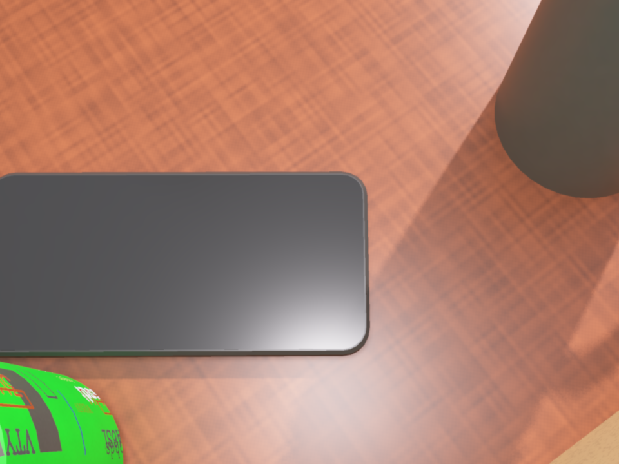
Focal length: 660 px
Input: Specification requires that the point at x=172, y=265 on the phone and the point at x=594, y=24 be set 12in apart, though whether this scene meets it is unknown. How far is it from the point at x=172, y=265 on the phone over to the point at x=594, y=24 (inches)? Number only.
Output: 6.7
